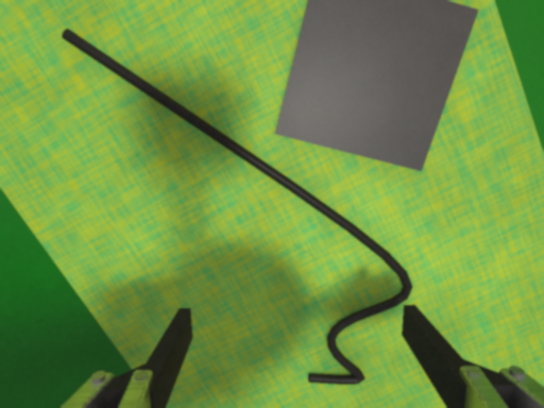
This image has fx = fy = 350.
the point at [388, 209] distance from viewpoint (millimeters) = 230
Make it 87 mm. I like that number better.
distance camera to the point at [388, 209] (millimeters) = 230
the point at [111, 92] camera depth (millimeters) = 209
